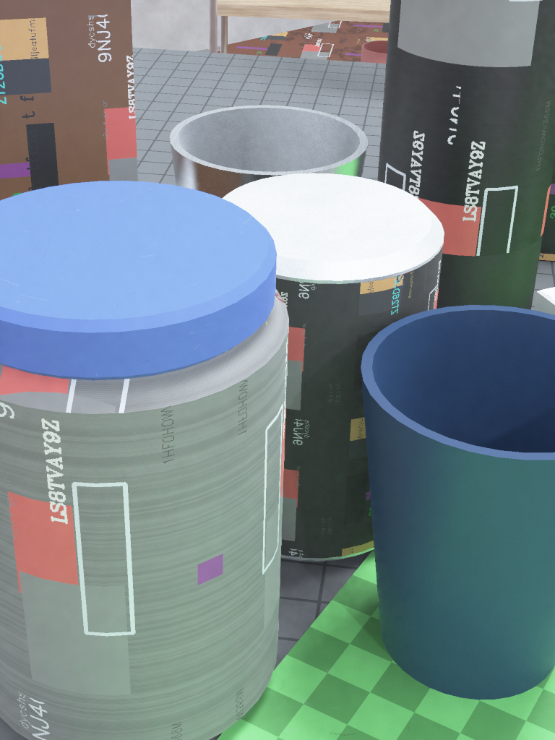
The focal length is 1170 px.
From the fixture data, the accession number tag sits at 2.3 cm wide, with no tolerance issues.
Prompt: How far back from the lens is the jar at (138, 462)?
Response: Approximately 25.7 cm.

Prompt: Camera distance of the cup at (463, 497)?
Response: Approximately 28.9 cm.

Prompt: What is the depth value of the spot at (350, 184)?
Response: Depth: 37.7 cm.

